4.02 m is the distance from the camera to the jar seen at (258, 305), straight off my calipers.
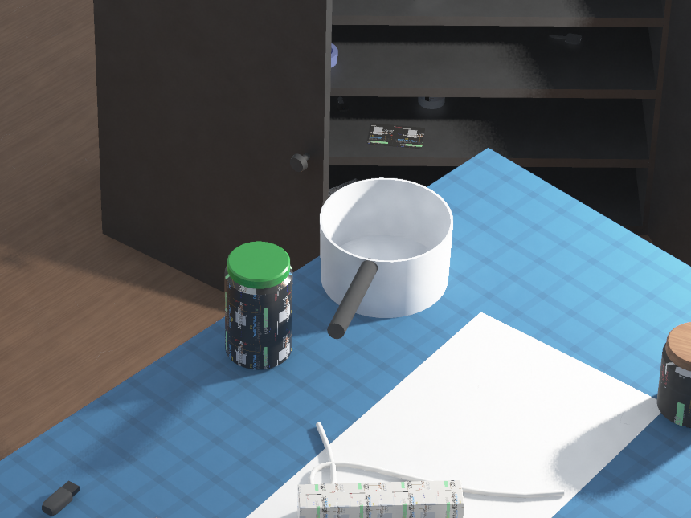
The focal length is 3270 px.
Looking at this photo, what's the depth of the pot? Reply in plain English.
Measured from the camera, the pot is 4.27 m away.
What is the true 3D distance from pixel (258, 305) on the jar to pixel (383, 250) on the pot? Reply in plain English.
A straight line from pixel (258, 305) on the jar to pixel (383, 250) on the pot would be 0.31 m long.
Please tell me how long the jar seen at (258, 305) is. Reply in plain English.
The span of the jar seen at (258, 305) along its longest direction is 0.16 m.
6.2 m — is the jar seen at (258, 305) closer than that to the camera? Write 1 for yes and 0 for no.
1
